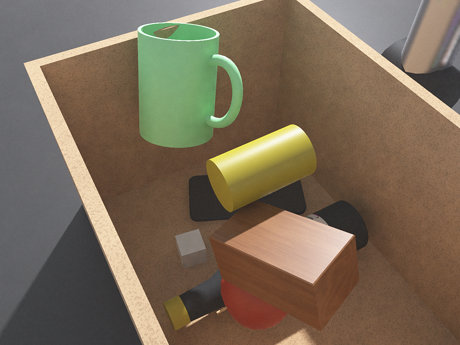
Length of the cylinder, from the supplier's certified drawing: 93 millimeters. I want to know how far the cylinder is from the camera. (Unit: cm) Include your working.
Physical size = 9.3 cm (as stated)
Edge pixels: (212, 188), (312, 146)
Size in pixels = sqrt((312 - 212)**2 + (188 - 146)**2) = 108 px
Focal length ~ 460 px
Distance = focal length * physical size / size in pixels = 460 * 9.3 / 108 = 39.6 cm
